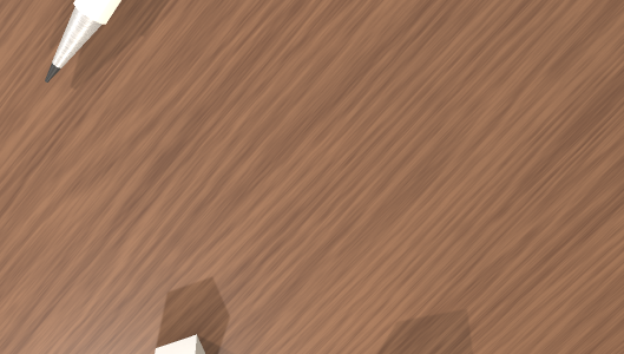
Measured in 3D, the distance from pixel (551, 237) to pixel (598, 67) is 8.7 centimeters.
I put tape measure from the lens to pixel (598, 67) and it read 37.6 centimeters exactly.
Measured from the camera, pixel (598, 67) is 37.6 centimeters away.
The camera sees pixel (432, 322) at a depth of 41.4 centimeters.
